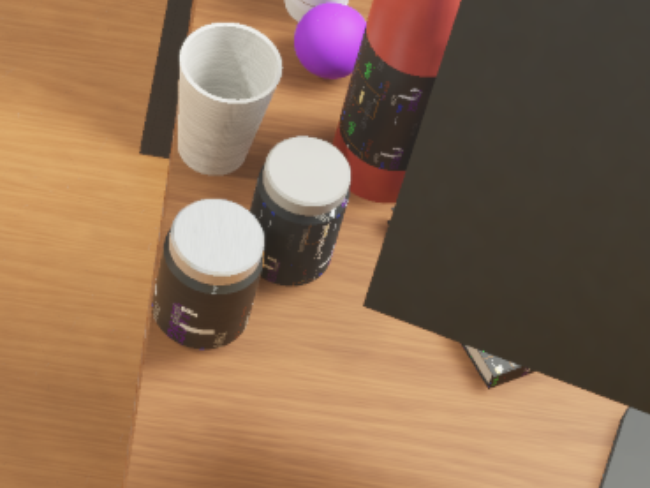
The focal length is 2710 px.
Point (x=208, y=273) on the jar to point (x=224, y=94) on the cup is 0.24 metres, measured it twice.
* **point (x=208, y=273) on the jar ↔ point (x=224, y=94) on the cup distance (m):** 0.24
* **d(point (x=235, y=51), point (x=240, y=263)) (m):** 0.22
